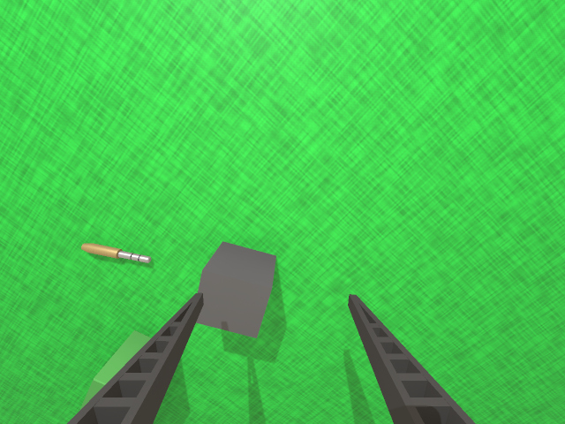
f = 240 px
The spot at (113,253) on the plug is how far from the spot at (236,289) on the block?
About 0.136 metres.
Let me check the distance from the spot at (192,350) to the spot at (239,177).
About 0.202 metres.
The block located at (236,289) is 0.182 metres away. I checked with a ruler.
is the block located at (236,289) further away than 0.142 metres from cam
Yes.
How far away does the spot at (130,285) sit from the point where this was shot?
About 0.249 metres.
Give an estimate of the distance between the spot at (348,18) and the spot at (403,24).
About 0.041 metres.
